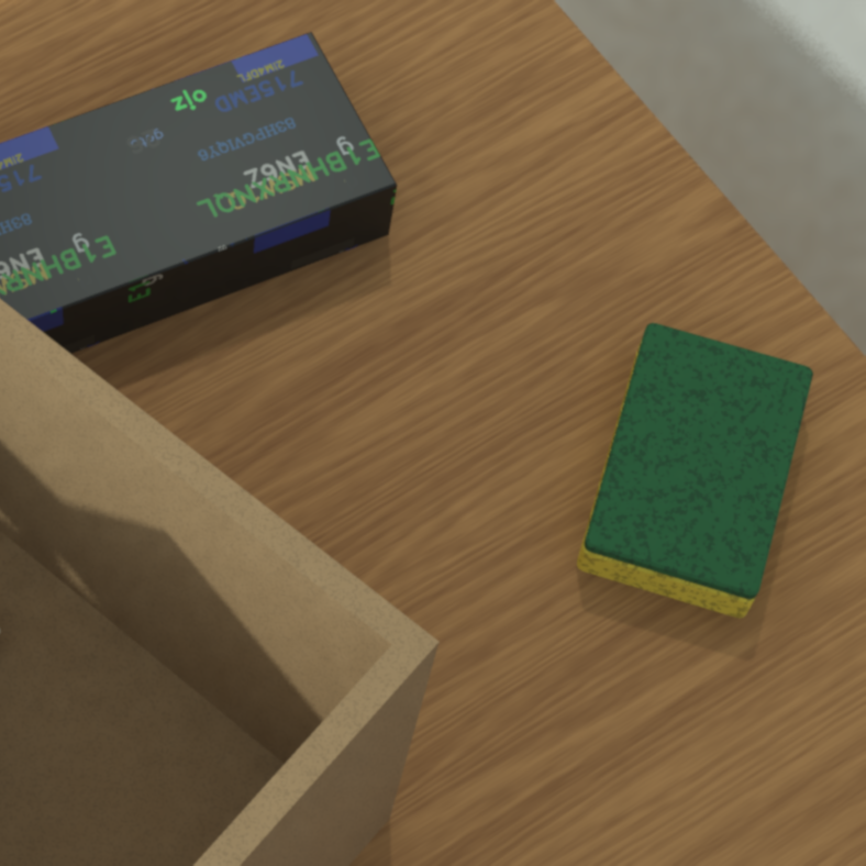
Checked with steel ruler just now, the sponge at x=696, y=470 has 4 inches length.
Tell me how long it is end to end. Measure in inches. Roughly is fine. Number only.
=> 4
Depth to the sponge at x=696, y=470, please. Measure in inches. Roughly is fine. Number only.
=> 37
